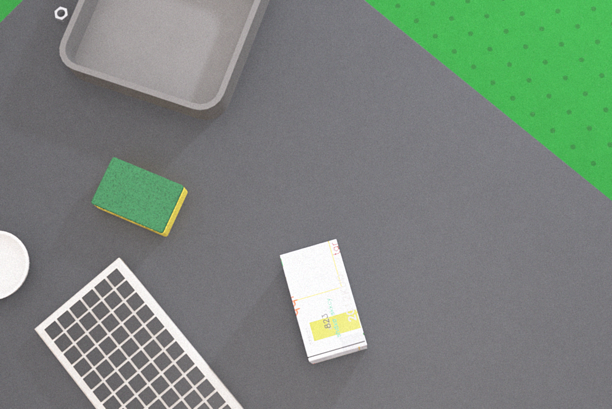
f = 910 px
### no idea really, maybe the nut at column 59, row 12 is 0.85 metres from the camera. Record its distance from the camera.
roughly 1.173 metres

